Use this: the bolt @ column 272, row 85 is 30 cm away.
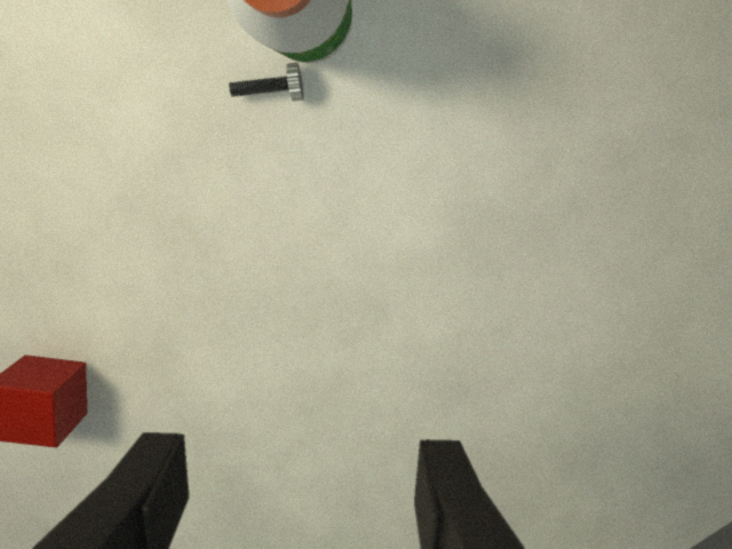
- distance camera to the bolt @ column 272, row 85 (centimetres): 30
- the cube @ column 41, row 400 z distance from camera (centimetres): 33.2
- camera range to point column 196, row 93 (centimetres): 31.4
